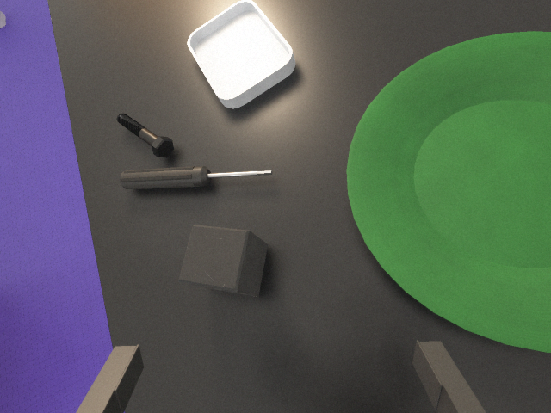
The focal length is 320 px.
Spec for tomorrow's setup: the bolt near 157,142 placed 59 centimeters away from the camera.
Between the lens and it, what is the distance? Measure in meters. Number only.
0.251

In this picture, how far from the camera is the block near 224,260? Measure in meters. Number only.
0.179

